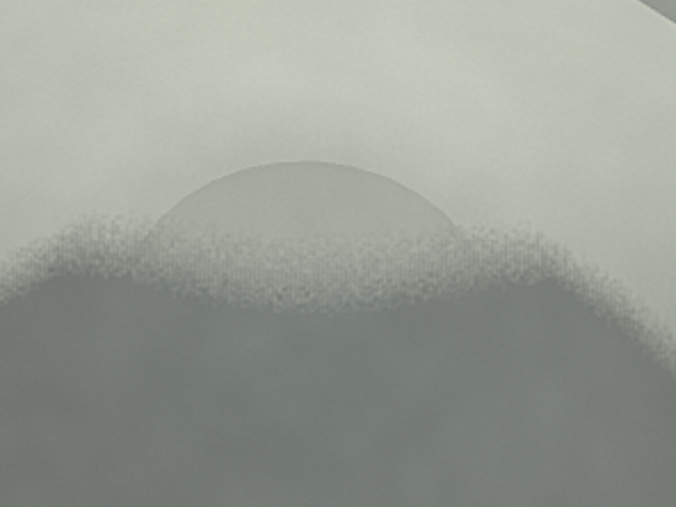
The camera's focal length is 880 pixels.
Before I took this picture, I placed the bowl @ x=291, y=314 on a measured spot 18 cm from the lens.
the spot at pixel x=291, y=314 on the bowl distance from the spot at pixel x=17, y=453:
6.4 cm.
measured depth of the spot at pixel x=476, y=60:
13.9 cm.
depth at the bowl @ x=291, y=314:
18 cm.
